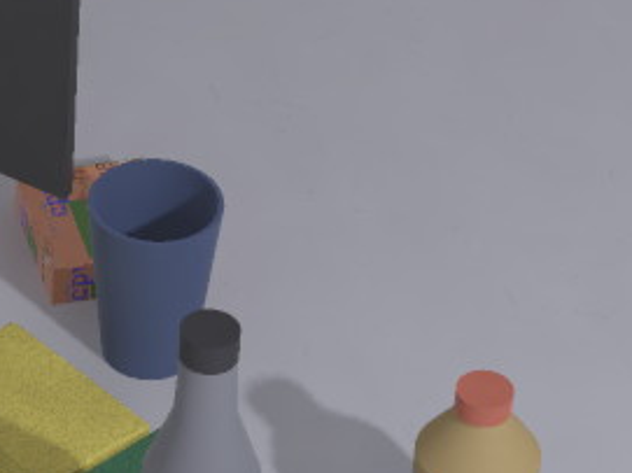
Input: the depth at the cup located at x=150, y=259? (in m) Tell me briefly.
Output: About 2.64 metres from the camera.
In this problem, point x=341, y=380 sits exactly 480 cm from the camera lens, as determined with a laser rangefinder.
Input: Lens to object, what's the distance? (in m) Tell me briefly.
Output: According to the information above, 4.8 metres.
